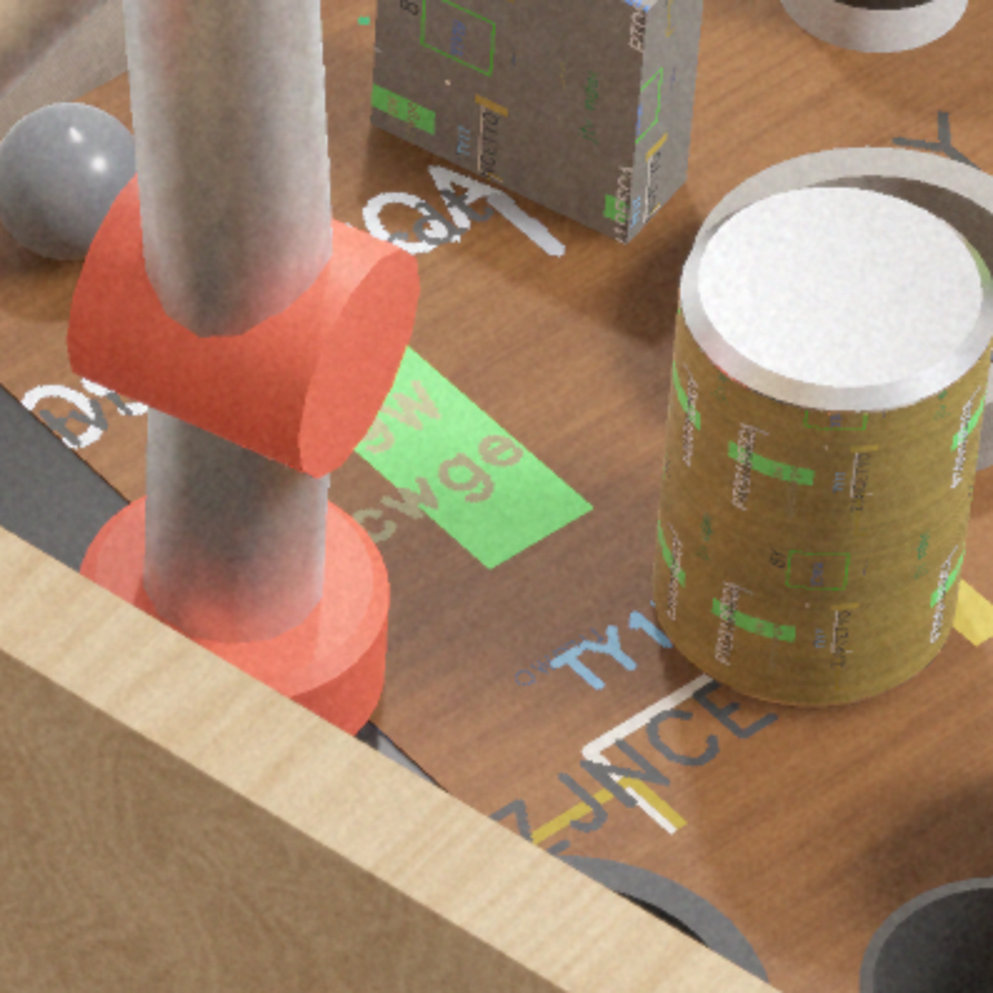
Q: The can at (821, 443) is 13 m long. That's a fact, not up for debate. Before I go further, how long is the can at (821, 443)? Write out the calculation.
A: 13 m can't be right, so I'll go by the picture.
Depth ≈ 185.0 cm
Opposite edges: (782, 701), (854, 191)
Size in the image = √((854 - 782)² + (701 - 191)²) = 515 px
Focal length ≈ 7760 px
Physical size = depth × size in the image / focal length = 185.0 × 515 / 7760 = 12.3 cm
